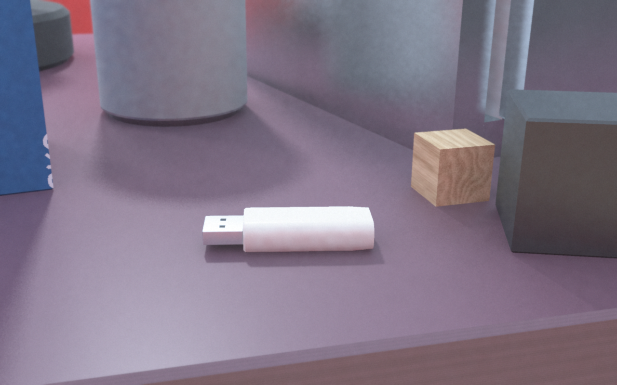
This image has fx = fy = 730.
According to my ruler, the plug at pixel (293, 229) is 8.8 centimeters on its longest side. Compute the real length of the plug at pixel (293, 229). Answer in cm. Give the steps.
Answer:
Real span = 8.8 cm (as stated)
There's nothing to calculate: the length is 8.8 cm.
